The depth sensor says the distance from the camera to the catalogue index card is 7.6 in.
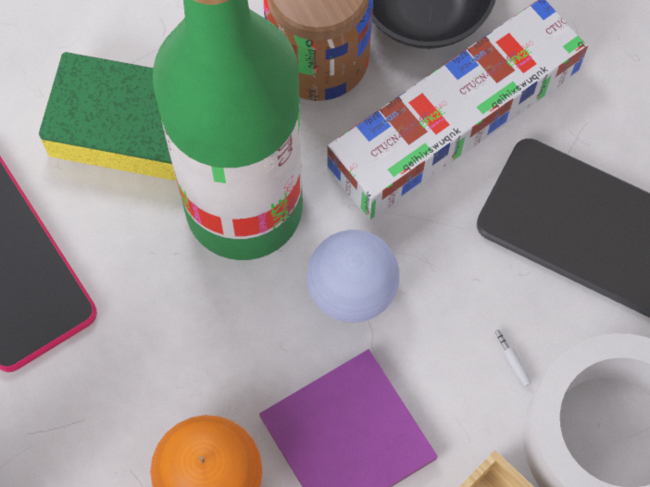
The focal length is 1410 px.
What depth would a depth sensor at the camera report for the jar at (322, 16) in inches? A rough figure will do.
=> 33
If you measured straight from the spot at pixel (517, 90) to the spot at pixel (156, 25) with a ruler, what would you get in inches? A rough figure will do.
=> 10
